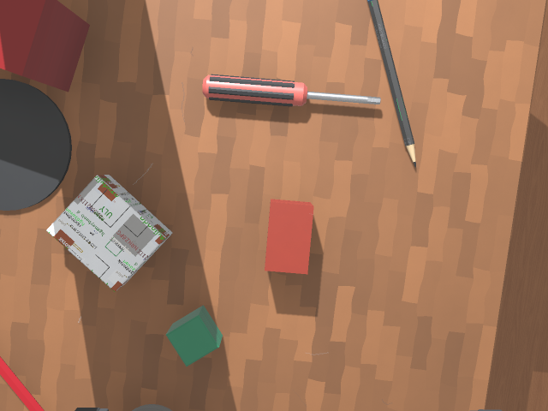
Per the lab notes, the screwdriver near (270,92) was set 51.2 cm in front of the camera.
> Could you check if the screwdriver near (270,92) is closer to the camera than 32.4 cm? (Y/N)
N
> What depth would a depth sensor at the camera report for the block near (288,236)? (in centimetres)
The z-distance from the camera to the block near (288,236) is 49.8 cm.
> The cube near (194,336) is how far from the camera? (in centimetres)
Seen from the camera, the cube near (194,336) lies at a depth of 51.7 cm.
